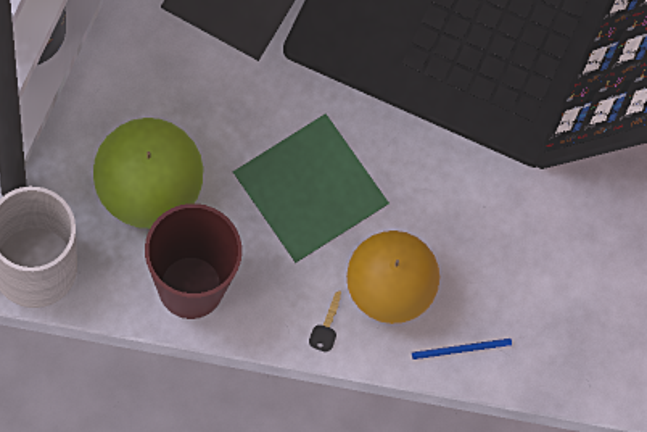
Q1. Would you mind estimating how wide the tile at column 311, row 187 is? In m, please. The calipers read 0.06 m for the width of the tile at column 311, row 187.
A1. 0.06 m

